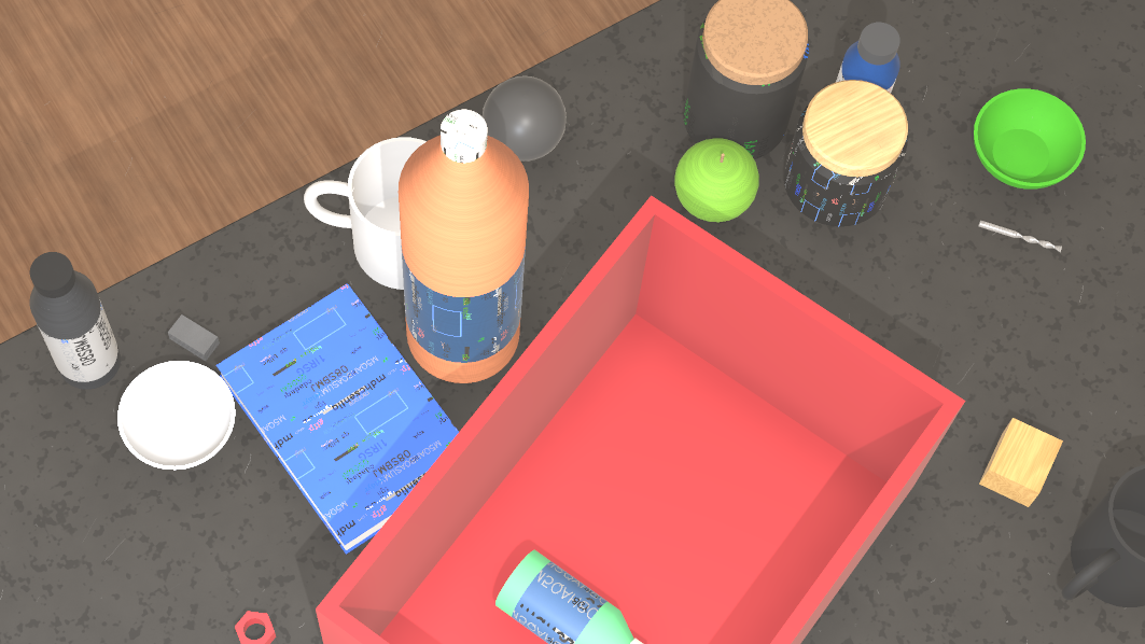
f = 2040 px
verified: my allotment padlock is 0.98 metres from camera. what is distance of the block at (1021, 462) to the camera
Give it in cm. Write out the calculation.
Real span ≈ 4.2 cm
Edges: (994, 450), (1047, 474)
Span in pixels = √((1047 - 994)² + (474 - 450)²) = 58 px
Distance = focal length × real span / span in pixels = 2040 × 4.2 / 58 = 147.7 cm
